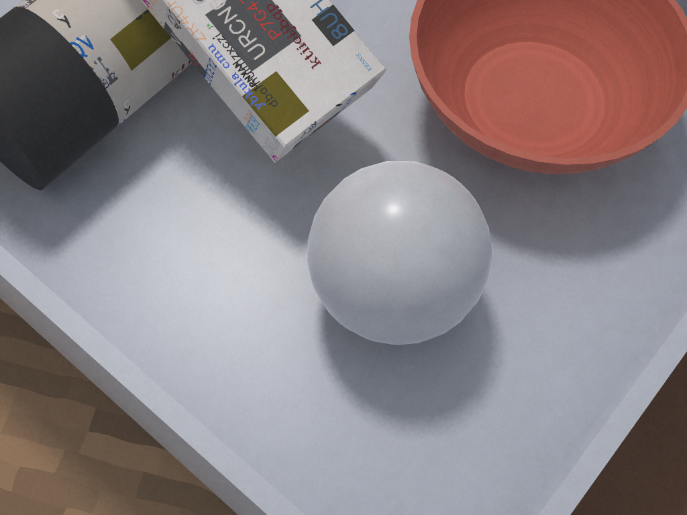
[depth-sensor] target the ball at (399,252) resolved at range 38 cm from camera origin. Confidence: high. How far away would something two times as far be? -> 76 cm
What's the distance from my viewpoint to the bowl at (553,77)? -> around 52.1 cm
